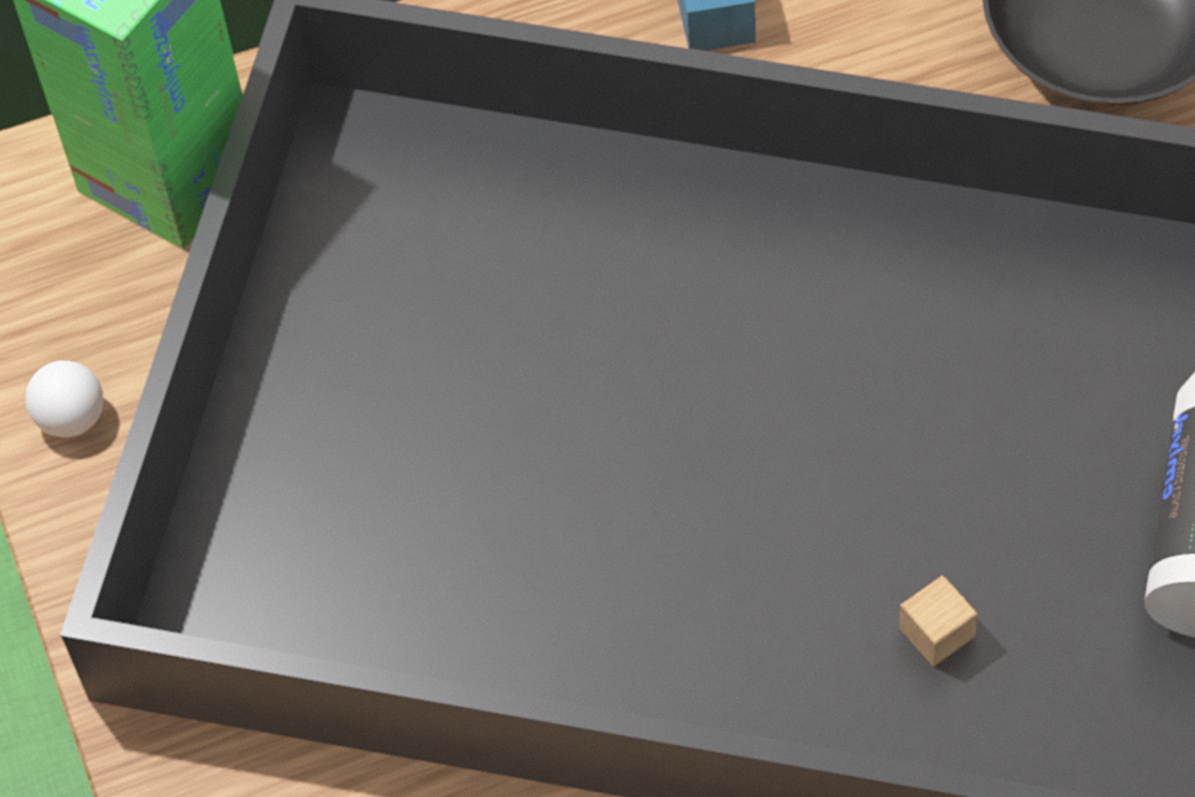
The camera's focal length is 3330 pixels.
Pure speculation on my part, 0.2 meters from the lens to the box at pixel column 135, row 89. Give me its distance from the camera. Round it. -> approx. 1.7 meters
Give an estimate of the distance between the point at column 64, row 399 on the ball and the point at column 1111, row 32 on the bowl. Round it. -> approx. 0.6 meters
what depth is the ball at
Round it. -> approx. 1.7 meters
